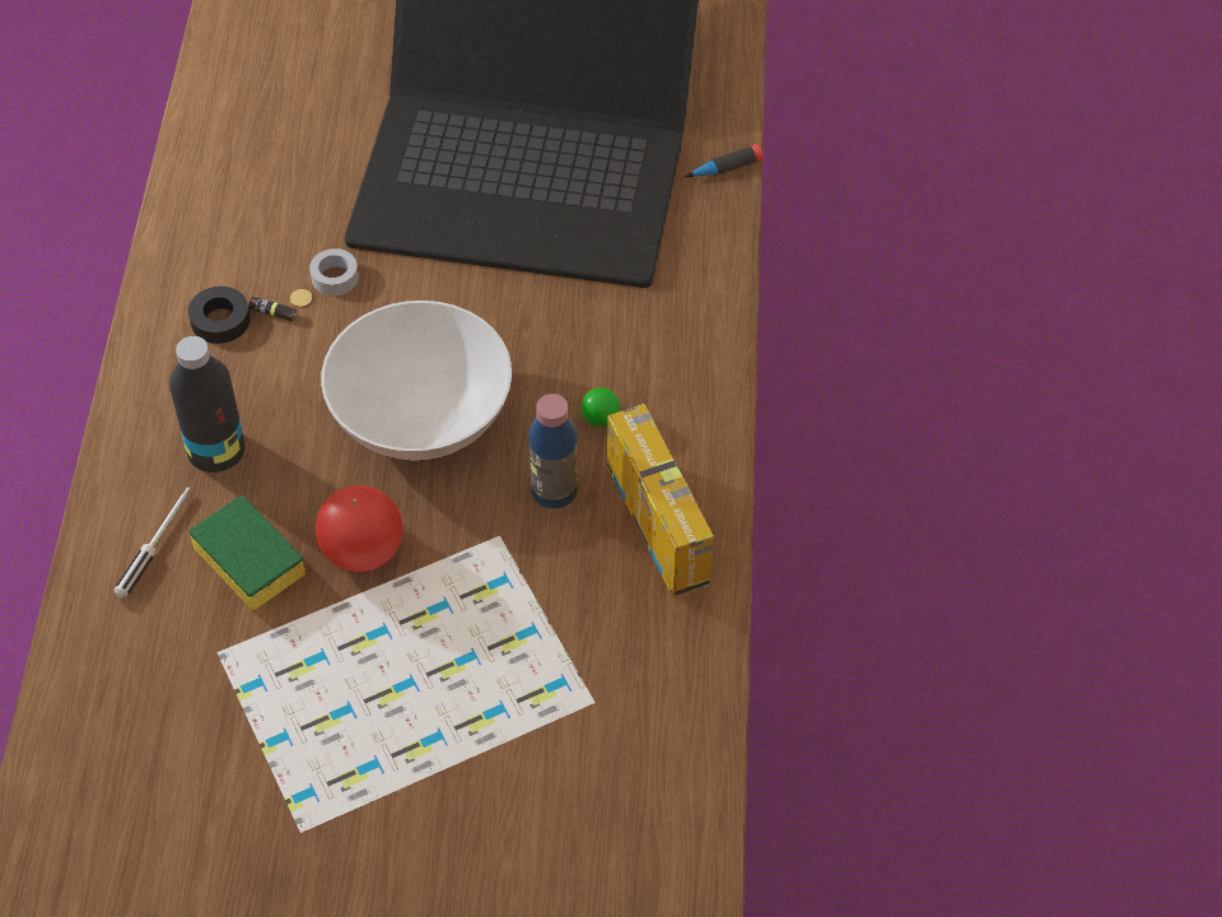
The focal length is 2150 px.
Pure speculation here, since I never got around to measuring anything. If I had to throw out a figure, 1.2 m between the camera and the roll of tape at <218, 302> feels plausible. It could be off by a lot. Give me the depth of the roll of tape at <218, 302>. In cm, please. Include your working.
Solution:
True span ~ 6.1 cm
Edges: (190, 322), (247, 307)
Span in pixels = sqrt((247 - 190)**2 + (322 - 307)**2) = 59 px
Depth = focal length * true span / span in pixels = 2150 * 6.1 / 59 = 222.3 cm
